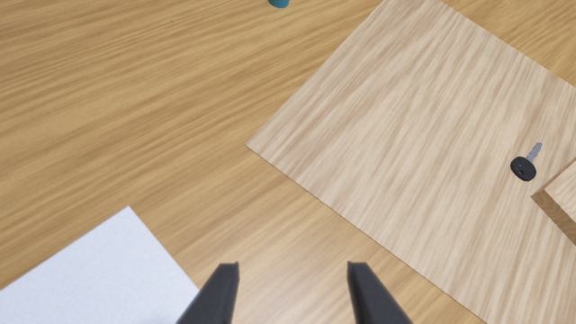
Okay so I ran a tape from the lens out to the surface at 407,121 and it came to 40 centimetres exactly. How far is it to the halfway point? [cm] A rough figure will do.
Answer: 20 centimetres
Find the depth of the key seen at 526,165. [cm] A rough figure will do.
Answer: 40 centimetres
